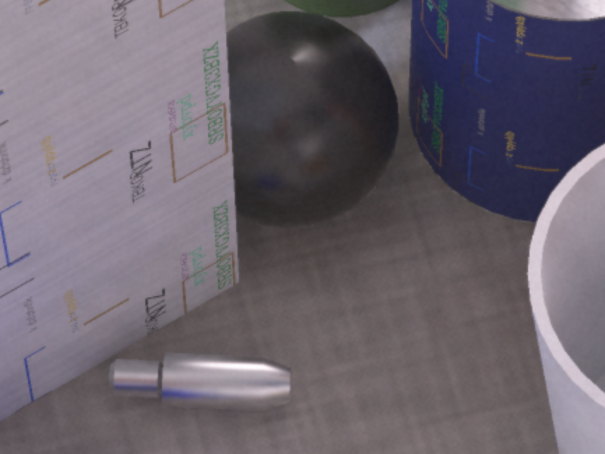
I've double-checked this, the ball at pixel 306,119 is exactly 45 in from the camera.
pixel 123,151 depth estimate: 42.1 in
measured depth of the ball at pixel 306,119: 45 in
